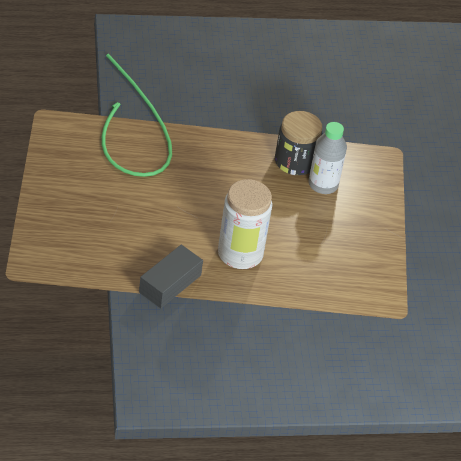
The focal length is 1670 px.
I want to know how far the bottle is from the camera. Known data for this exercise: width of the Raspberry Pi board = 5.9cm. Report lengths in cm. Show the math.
Physical size ~ 5.3 cm
Endpoints: (313, 154), (343, 161)
Apparent size = sqrt((343 - 313)**2 + (161 - 154)**2) = 31 px
Distance from the camera = focal length * physical size / apparent size = 1670 * 5.3 / 31 = 285.5 cm
